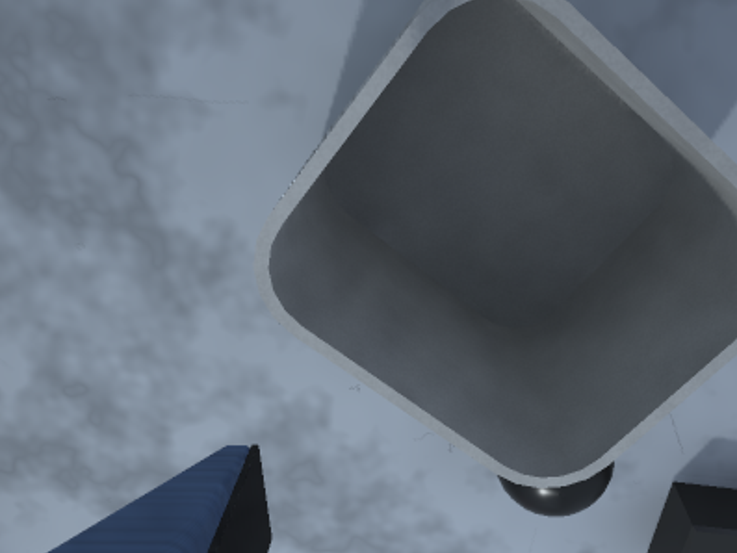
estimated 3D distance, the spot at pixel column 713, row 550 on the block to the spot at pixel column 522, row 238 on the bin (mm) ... 134
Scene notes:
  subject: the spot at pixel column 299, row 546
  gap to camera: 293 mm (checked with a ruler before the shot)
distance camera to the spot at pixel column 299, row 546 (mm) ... 293
